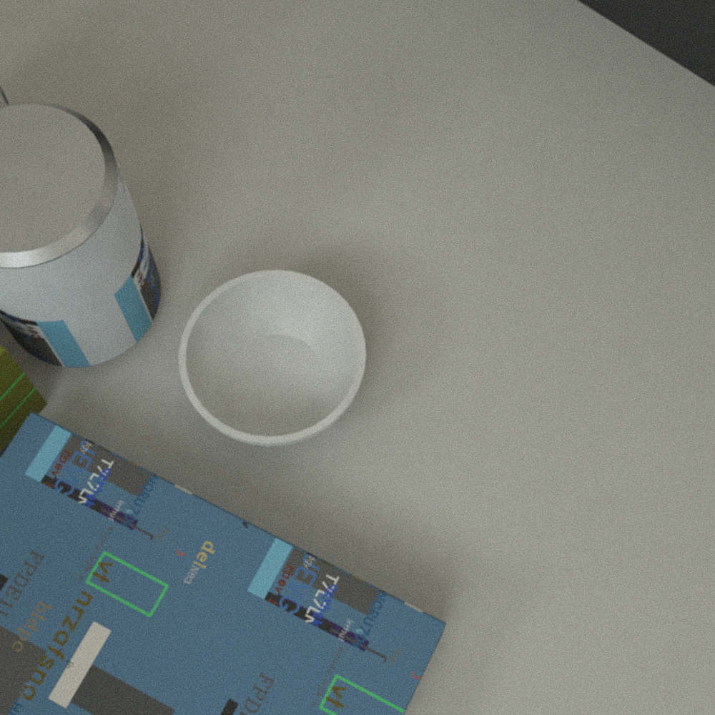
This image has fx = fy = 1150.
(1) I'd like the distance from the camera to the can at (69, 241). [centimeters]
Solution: 43.4 centimeters
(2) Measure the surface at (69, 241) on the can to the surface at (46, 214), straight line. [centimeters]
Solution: 1.4 centimeters
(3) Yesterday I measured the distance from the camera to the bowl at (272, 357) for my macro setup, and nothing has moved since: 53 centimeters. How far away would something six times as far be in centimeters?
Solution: 318 centimeters
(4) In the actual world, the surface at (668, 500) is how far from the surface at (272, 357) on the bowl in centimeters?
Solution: 18.8 centimeters
